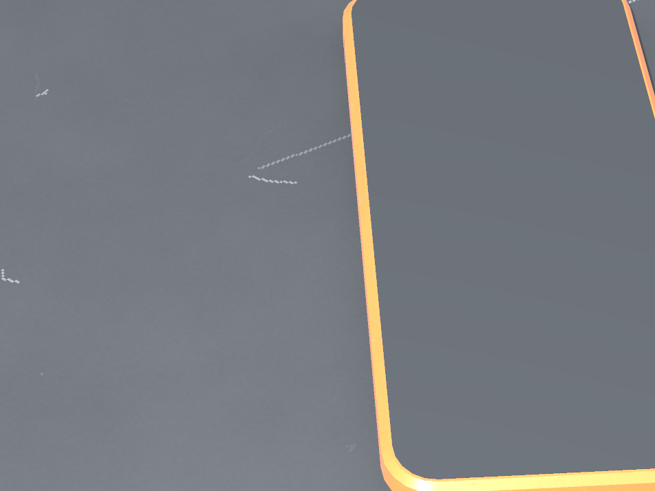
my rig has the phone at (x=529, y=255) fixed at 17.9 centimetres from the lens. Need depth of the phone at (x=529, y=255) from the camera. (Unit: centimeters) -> 17.9 cm
